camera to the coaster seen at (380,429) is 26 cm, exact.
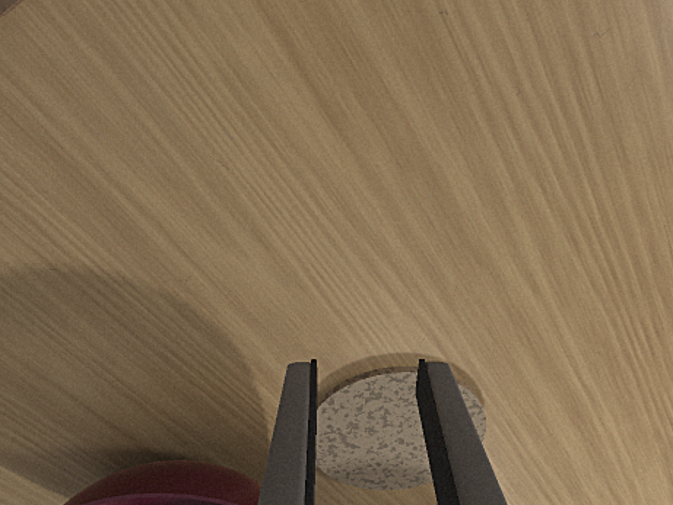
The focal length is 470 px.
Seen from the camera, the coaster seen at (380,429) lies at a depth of 26 cm.
